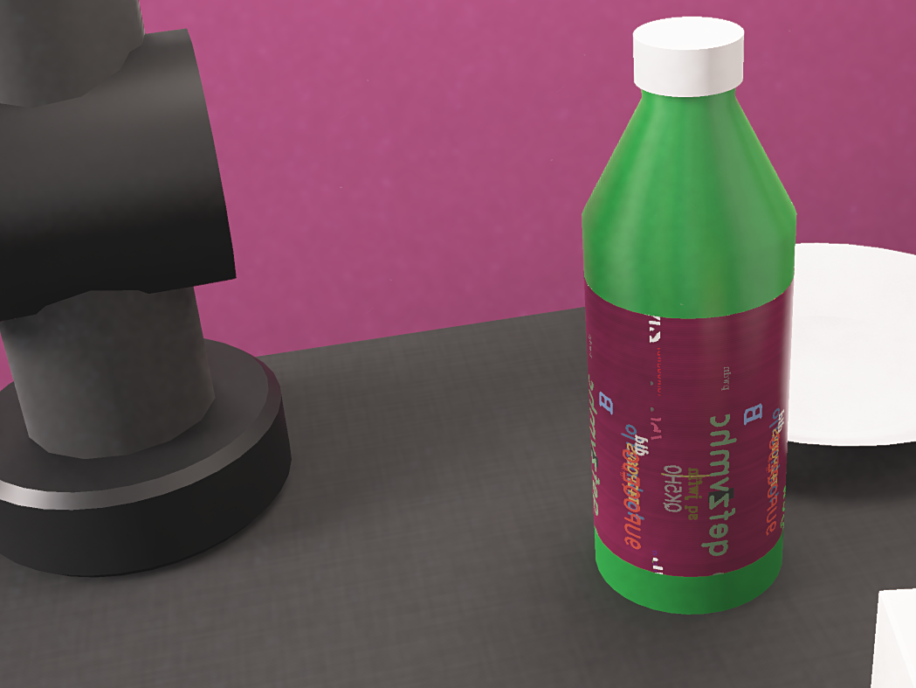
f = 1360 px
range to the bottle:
38 cm
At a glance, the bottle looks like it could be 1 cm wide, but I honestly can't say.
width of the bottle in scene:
6 cm
